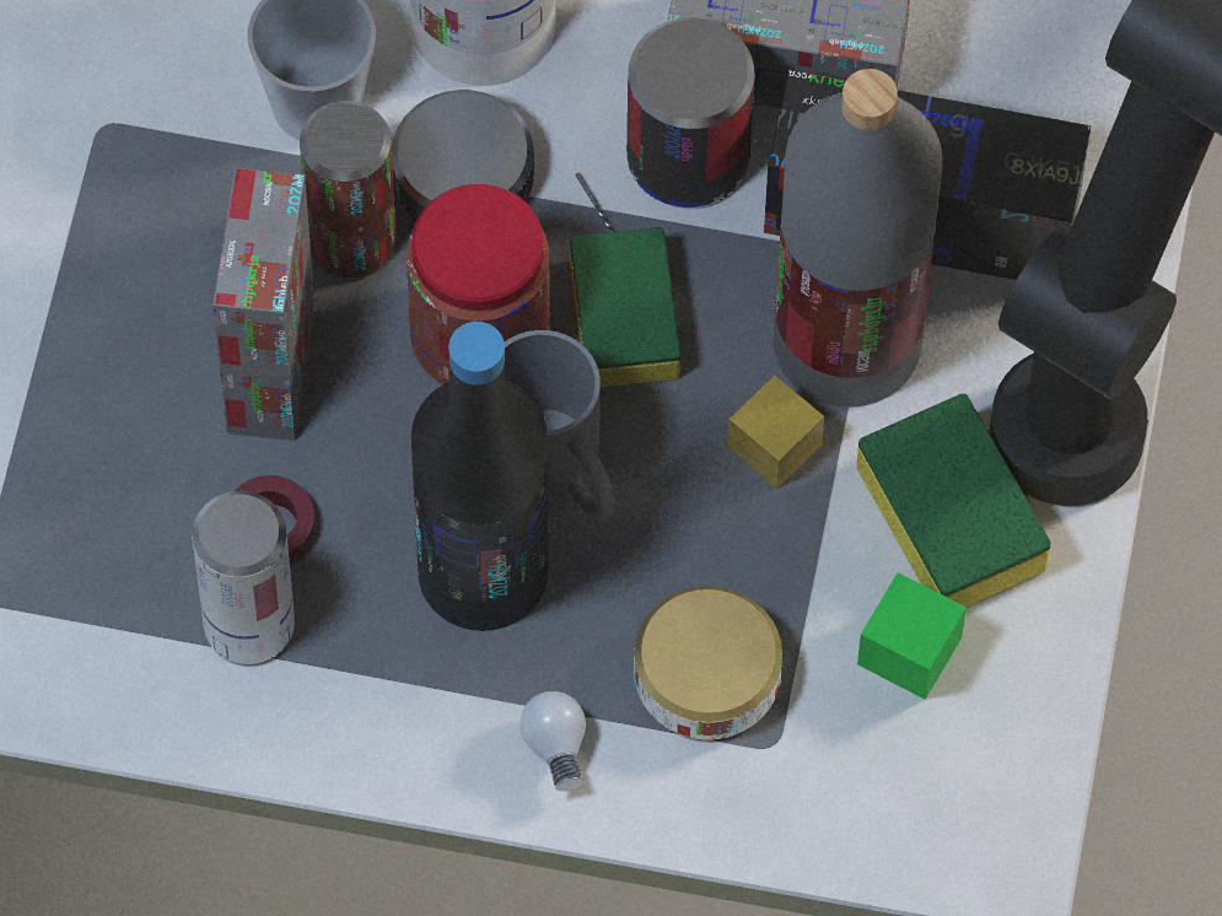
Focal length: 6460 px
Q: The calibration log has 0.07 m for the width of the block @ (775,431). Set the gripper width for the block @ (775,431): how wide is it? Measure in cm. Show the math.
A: True size = 7.0 cm (given)
There's nothing to calculate: the width is 7.0 cm.
